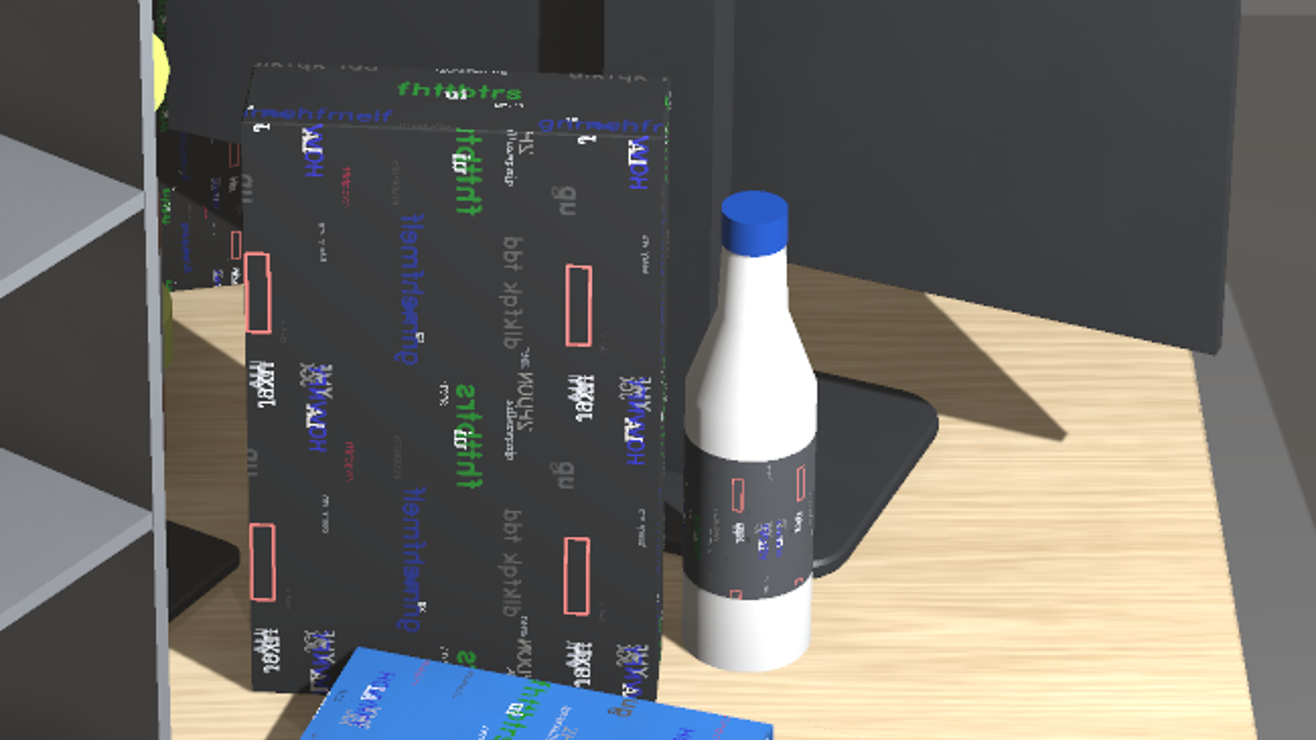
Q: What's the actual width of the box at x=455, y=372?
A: 0.19m.
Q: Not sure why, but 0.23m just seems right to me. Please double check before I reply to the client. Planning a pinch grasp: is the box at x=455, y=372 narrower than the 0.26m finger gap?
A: Yep.
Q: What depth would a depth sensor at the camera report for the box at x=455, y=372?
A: 3.4m.
